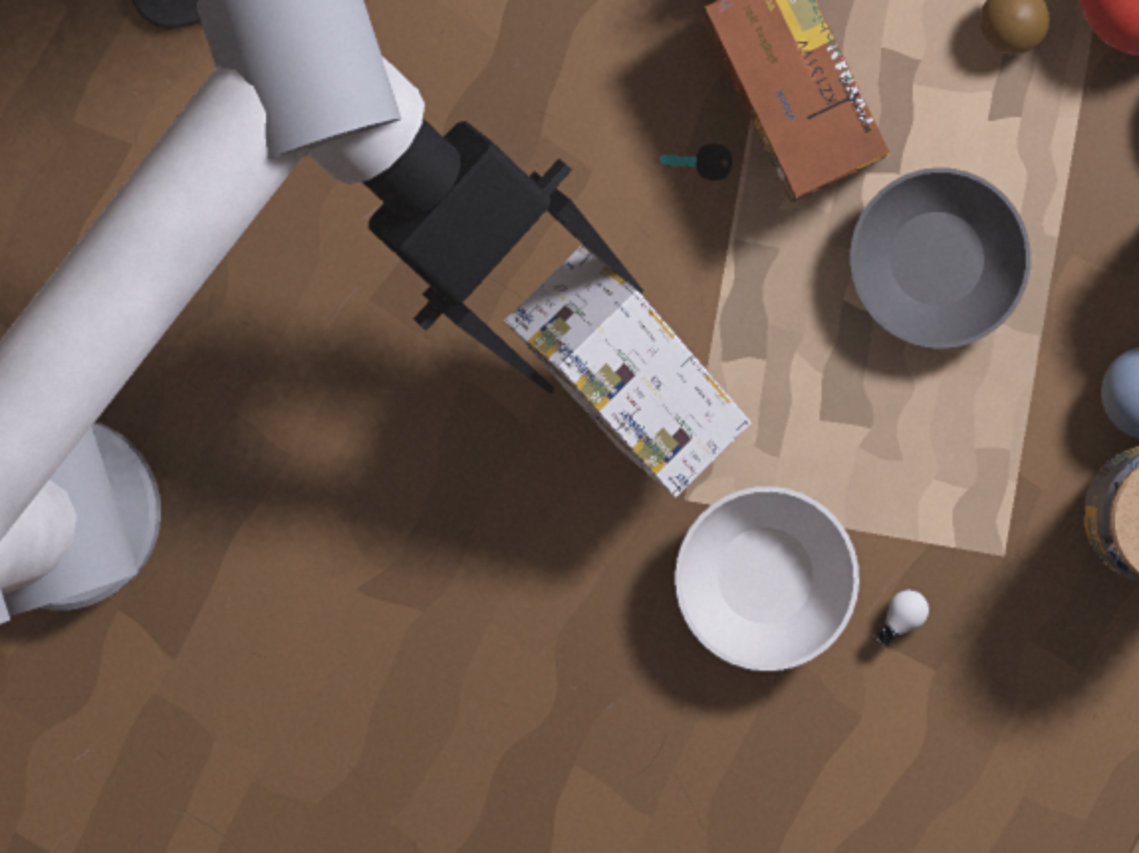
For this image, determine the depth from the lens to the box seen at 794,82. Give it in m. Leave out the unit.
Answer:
2.57
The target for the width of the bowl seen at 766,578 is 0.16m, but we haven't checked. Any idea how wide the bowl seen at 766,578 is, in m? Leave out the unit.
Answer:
0.11
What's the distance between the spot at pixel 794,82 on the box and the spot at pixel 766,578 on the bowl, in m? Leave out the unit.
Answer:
0.31
